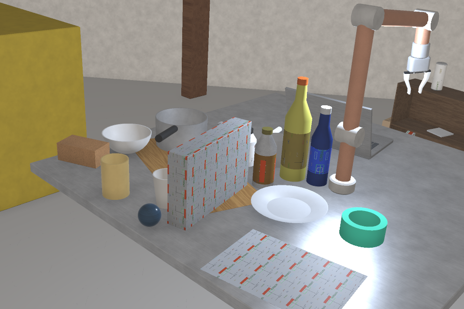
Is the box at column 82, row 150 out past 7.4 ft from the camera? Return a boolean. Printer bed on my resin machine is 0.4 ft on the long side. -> false
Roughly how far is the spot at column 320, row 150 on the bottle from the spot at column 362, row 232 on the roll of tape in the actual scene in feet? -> 1 ft
